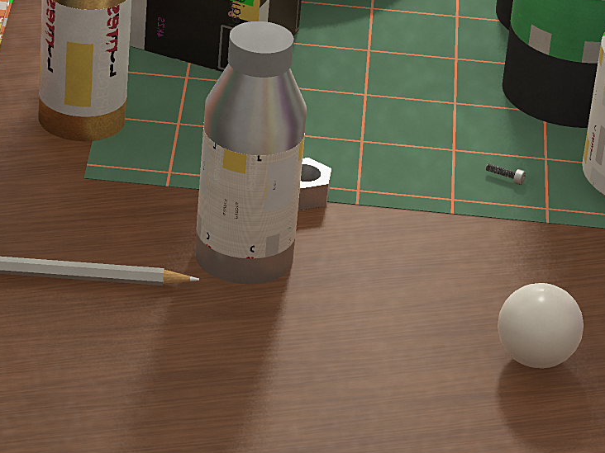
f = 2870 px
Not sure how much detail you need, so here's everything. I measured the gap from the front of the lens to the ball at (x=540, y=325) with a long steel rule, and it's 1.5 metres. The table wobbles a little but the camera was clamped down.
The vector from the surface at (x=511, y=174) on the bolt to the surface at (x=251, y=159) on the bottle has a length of 0.2 metres.
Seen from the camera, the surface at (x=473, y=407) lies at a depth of 1.5 metres.
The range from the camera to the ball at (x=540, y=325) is 1.5 metres.
